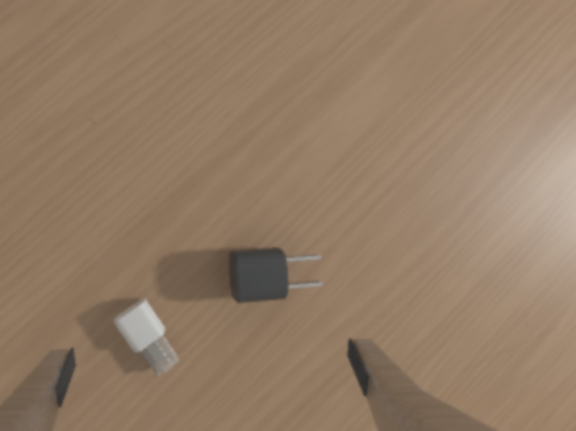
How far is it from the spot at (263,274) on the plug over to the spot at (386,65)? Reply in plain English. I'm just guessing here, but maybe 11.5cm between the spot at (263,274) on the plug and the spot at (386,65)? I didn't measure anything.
Around 12.8cm.
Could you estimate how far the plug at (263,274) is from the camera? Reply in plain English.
The camera is 22.2cm from the plug at (263,274).
